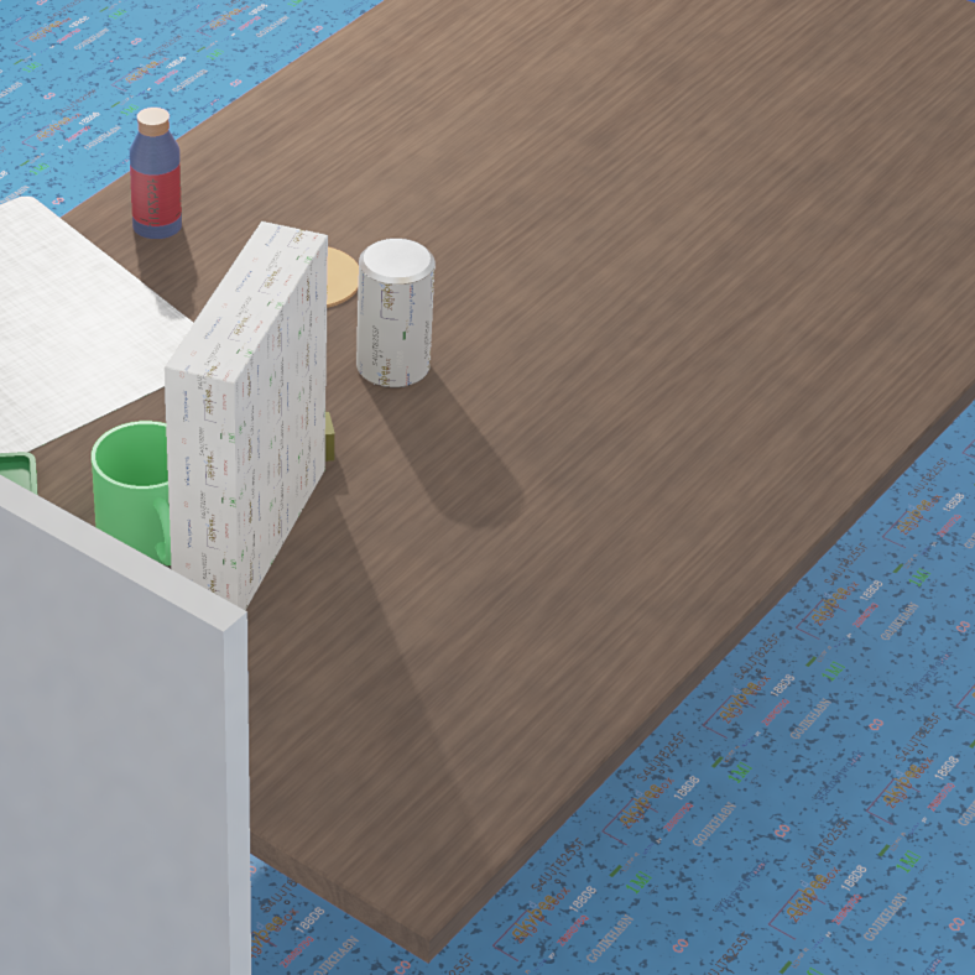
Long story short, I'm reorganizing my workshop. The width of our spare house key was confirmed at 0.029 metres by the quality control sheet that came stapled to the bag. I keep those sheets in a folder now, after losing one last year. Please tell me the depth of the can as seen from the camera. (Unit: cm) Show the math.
True size ≈ 6.4 cm
Edge pixels: (357, 312), (430, 314)
Size in pixels = √((430 − 357)² + (314 − 312)²) = 73 px
Focal length ≈ 2570 px
Distance from the camera = focal length × true size ÷ size in pixels = 2570 × 6.4 ÷ 73 = 225.3 cm
